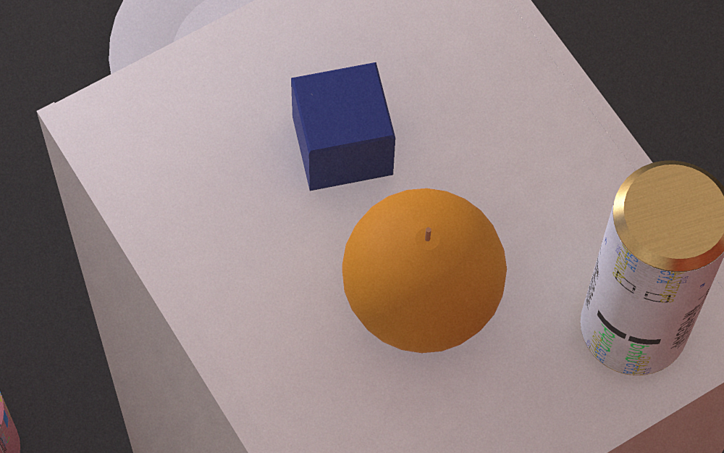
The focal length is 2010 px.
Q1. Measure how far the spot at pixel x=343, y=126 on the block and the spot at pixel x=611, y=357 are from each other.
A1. 6.8 inches

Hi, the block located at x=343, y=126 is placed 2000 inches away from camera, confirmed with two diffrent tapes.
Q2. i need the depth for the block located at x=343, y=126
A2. I think there's been a mix-up: it looks like 38.7 inches, not 2000 inches.

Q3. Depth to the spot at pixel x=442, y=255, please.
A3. 36.3 inches

